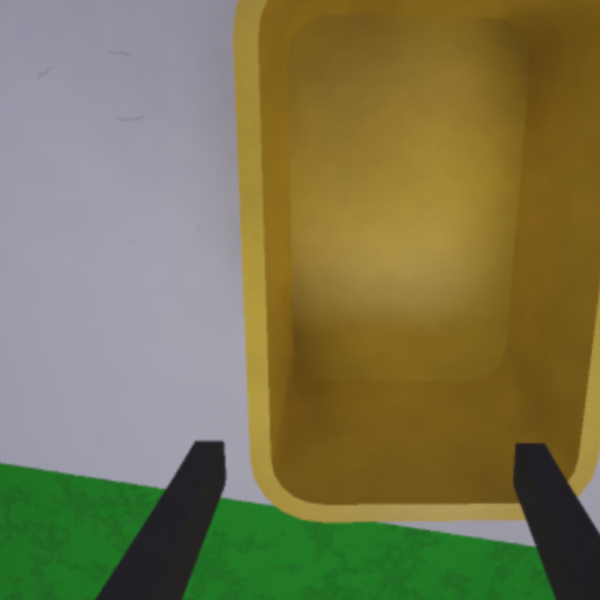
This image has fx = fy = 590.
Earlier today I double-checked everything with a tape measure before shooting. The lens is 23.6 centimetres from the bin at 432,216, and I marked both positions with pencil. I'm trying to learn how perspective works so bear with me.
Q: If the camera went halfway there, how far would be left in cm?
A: 11.8 centimetres.
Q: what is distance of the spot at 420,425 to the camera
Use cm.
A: 22.5 centimetres.
